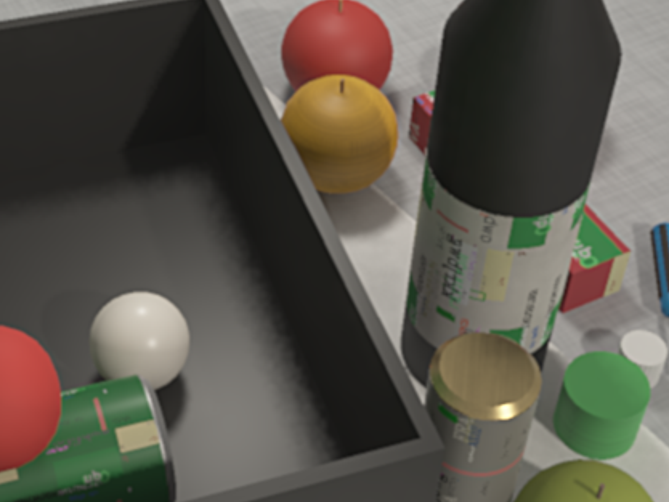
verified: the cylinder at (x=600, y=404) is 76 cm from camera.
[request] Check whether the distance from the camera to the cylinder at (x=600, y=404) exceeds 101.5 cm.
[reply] no
